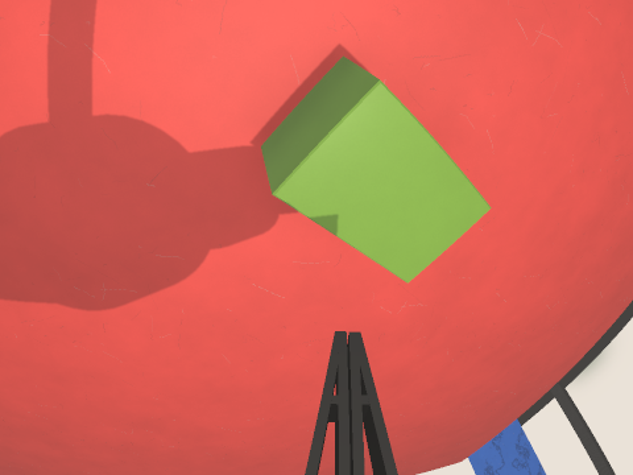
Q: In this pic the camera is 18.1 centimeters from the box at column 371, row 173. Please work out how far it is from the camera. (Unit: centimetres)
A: 18.1
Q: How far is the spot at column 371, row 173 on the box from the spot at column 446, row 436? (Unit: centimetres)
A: 71.8
